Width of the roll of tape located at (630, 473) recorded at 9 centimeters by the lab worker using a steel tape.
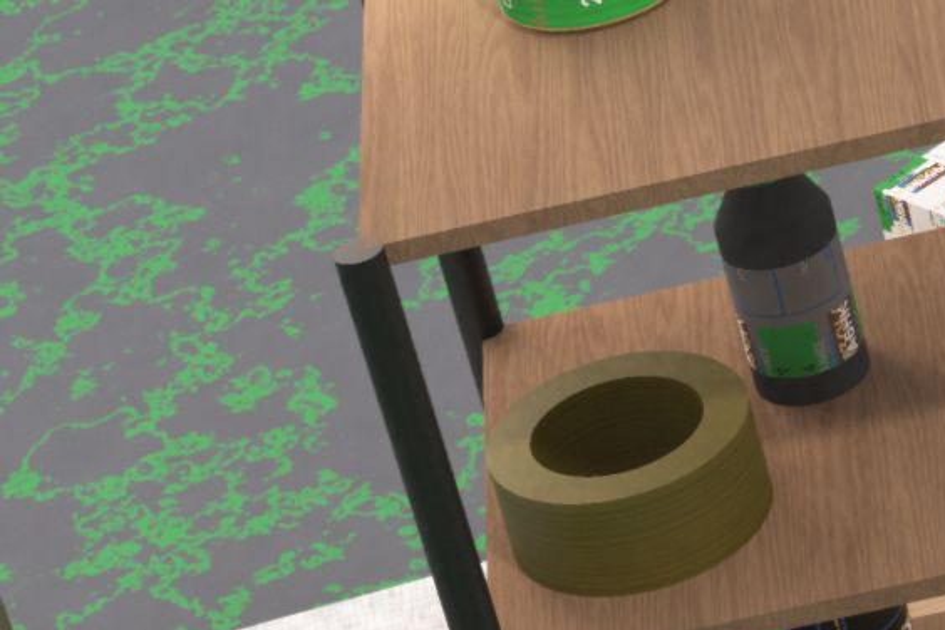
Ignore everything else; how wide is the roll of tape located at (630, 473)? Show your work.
Real size = 9.0 cm, as given
So the width is 9.0 cm.
